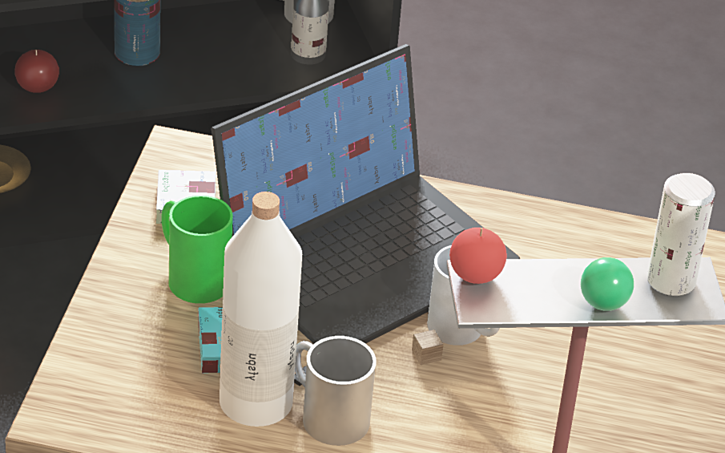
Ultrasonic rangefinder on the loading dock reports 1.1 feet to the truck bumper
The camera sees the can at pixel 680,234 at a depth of 8 feet.
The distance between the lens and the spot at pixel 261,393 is 8.9 feet.
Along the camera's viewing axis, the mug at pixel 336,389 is 8.7 feet out.
